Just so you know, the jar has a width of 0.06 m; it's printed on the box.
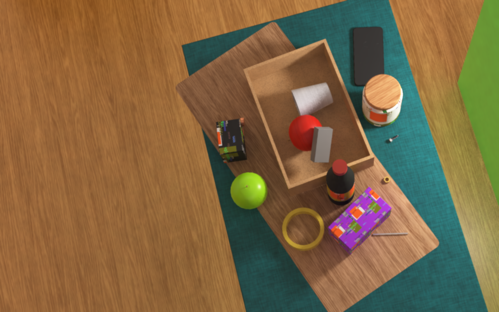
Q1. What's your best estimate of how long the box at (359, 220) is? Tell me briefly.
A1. 0.1 m end to end.

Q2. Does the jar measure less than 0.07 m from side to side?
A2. Yes.

